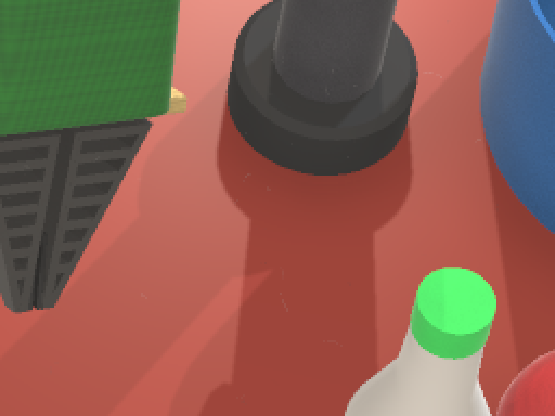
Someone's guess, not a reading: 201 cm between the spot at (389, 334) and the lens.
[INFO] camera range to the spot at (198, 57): 197 cm
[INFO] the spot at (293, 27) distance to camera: 190 cm
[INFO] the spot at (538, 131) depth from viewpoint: 190 cm
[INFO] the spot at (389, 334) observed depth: 190 cm
